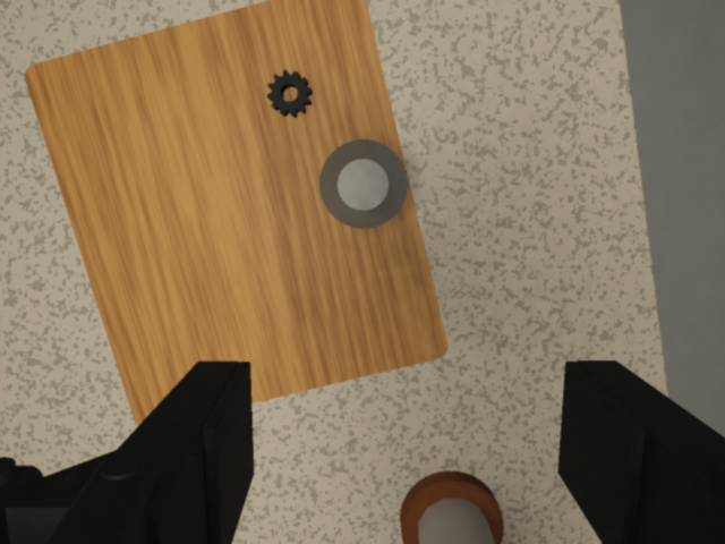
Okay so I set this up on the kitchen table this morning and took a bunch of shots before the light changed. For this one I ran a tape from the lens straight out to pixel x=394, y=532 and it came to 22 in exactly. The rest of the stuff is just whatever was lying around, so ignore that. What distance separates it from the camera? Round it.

22 in

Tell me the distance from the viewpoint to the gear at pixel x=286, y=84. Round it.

approx. 19 in

